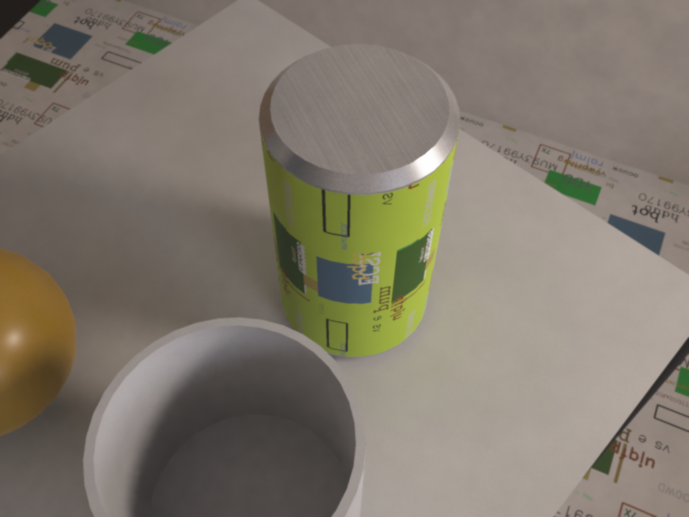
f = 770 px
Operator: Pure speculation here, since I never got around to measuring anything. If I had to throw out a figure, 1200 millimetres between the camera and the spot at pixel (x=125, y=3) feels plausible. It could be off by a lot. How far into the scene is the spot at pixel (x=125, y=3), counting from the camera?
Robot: Approximately 1238 millimetres
